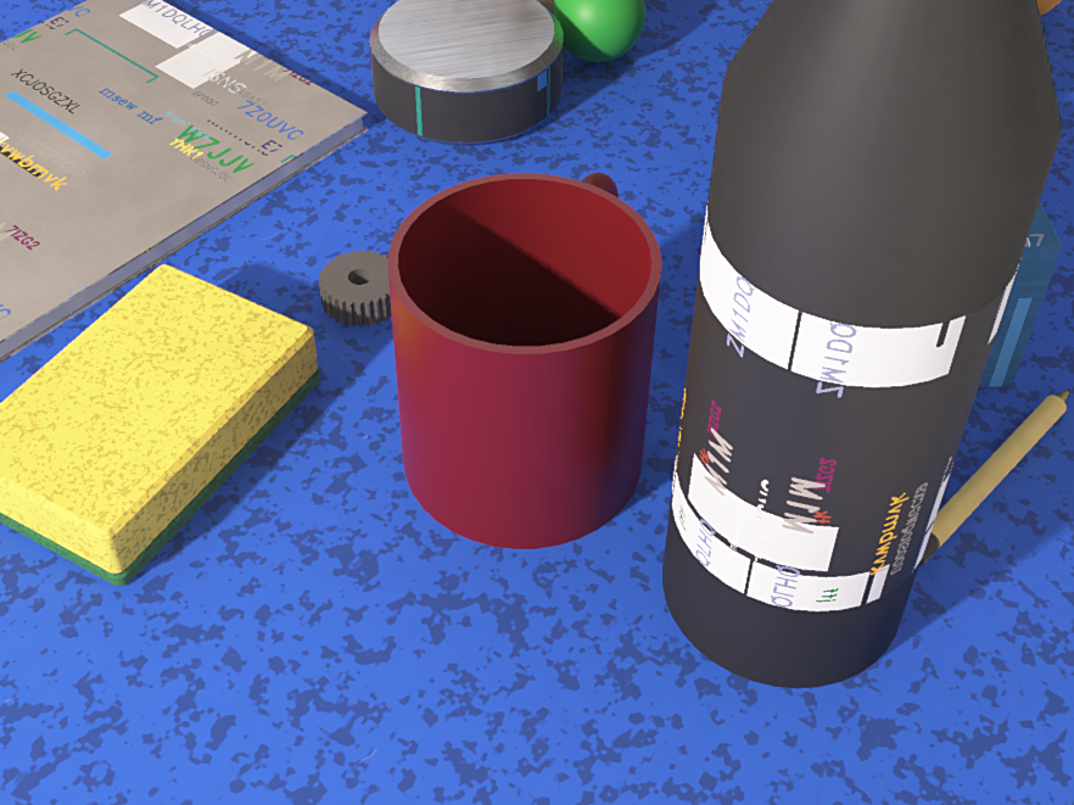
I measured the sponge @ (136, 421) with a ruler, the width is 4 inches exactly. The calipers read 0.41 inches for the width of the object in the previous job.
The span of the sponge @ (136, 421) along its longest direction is 6 inches.
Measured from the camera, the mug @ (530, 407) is 22.8 inches away.
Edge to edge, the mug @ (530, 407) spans 4.3 inches.
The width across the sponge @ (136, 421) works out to 4 inches.
